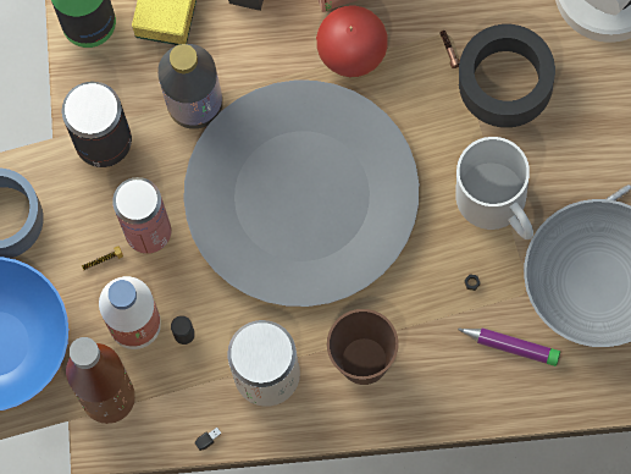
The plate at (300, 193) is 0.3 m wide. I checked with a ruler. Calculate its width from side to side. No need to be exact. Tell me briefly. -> The true width of the plate at (300, 193) is 0.3 m.
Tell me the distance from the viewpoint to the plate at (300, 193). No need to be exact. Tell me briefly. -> Along the camera's viewing axis, the plate at (300, 193) is 3.5 m out.
